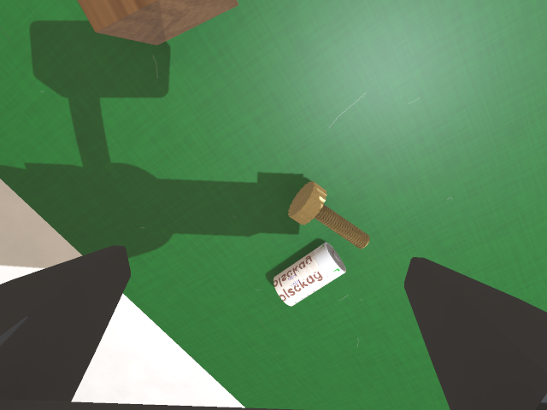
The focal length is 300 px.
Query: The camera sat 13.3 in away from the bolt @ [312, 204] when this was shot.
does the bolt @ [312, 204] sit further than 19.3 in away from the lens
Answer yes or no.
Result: no
